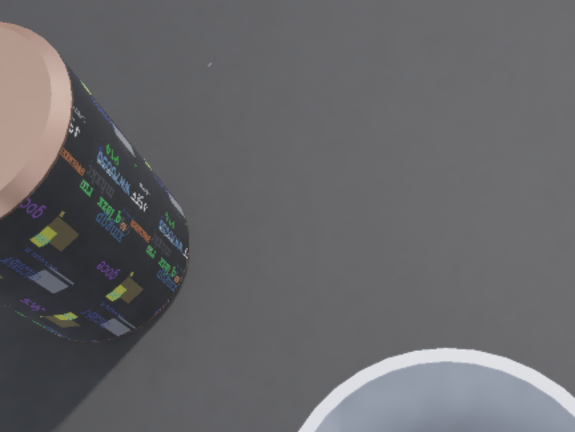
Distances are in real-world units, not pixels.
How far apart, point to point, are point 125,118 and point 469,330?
177 millimetres.
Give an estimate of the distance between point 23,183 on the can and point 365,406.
109 millimetres.
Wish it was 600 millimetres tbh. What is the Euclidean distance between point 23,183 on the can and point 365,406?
109 millimetres.
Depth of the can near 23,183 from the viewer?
215 millimetres.
